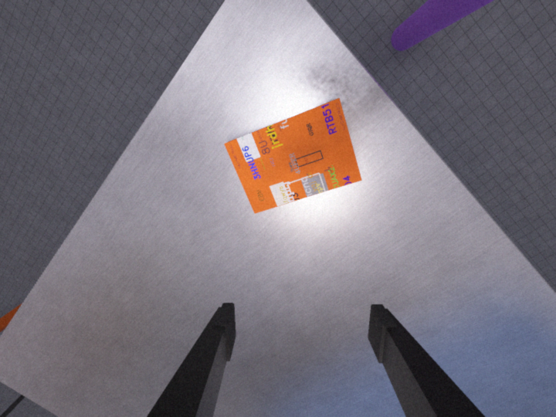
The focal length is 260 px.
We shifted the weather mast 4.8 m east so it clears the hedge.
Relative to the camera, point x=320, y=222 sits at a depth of 0.45 m.
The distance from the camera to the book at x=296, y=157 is 0.39 m.
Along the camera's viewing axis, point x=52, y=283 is 0.59 m out.
